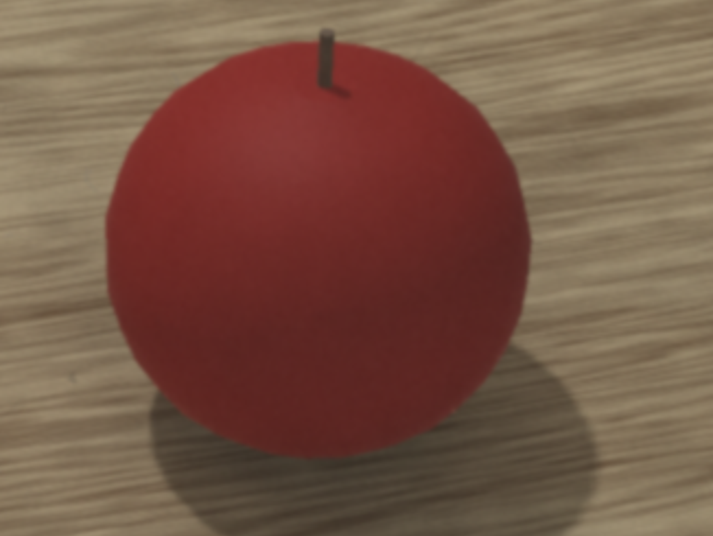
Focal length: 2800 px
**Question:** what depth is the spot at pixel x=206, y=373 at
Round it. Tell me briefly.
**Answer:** Maybe 46 cm.

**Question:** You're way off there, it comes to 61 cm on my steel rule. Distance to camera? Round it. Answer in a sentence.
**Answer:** That's 61 cm.

